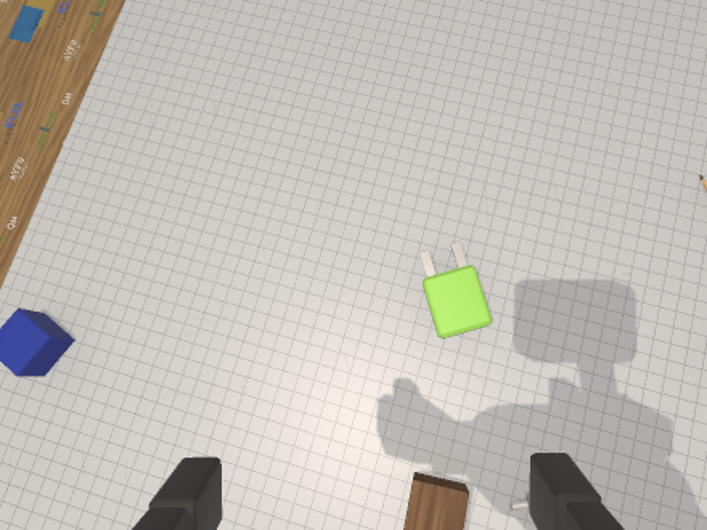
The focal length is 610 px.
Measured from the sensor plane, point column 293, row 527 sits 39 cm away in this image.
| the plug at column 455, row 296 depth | 39.1 cm |
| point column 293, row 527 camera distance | 39 cm |
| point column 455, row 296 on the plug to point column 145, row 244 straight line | 22 cm |
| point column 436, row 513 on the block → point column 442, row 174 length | 21.7 cm |
